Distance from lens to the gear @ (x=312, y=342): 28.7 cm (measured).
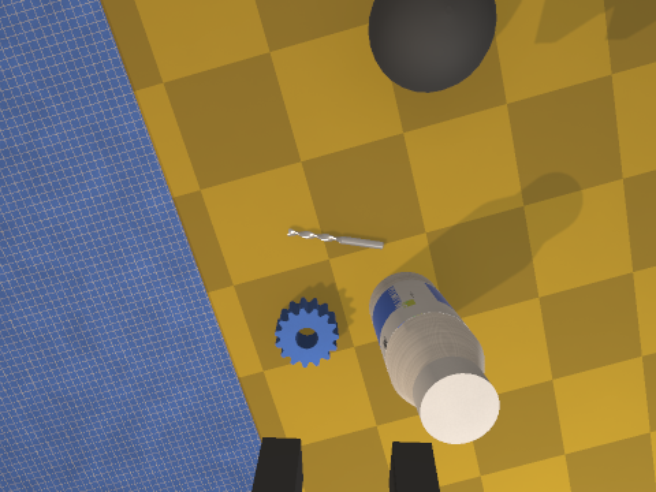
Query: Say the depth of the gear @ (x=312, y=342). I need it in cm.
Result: 28.7
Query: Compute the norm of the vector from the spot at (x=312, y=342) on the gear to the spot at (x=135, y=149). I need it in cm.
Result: 79
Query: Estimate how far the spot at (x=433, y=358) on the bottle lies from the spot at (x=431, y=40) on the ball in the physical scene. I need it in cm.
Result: 14.3
